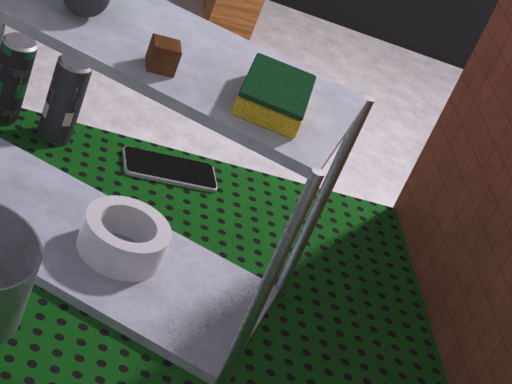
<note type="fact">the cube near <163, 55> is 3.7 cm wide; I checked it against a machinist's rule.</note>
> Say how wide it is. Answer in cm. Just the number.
3.7
